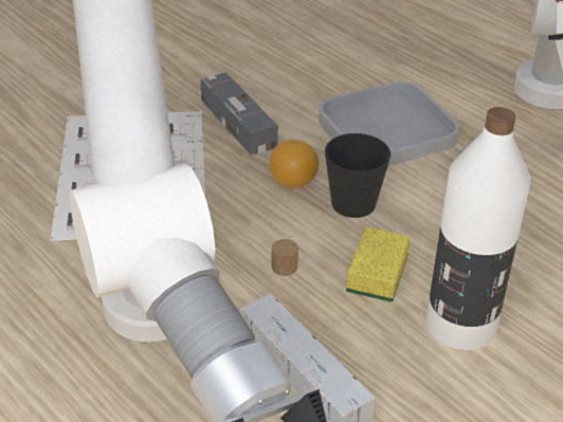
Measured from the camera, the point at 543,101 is 1549 millimeters away.
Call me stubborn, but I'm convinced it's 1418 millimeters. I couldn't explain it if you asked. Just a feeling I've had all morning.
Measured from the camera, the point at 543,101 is 1549 millimeters away.
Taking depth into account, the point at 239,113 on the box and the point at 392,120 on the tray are 247 millimeters apart.
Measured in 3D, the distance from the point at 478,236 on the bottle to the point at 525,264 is 260 millimeters.
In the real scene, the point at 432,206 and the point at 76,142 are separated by 546 millimeters, point to point.
